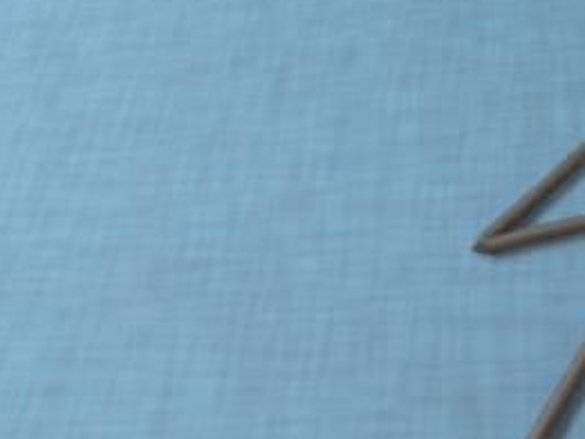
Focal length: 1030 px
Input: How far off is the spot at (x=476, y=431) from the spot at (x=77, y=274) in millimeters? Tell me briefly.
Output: ~95 mm
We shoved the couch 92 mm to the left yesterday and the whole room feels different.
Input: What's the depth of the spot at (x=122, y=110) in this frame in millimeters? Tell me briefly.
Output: 252 mm from the camera.
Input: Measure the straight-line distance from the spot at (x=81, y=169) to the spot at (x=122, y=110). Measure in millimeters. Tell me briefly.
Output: Close to 18 mm.
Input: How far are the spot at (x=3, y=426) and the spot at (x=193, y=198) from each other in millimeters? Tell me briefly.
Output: roughly 60 mm
